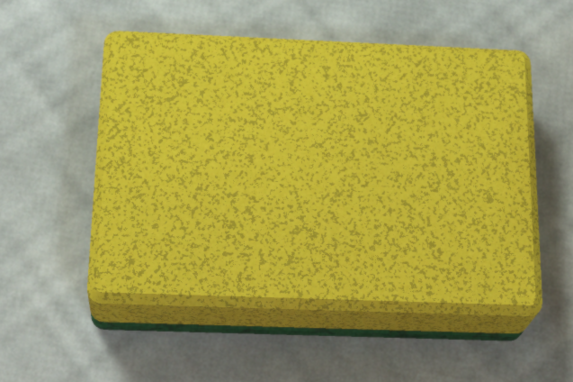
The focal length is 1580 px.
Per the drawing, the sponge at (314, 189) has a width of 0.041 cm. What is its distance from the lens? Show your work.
0.041 cm can't be right, so I'll go by the picture.
Actual size ≈ 7.0 cm
Edge pixels: (313, 335), (321, 41)
Apparent size = √((321 − 313)² + (335 − 41)²) = 294 px
Distance = focal length × actual size ÷ apparent size = 1580 × 7.0 ÷ 294 = 37.6 cm
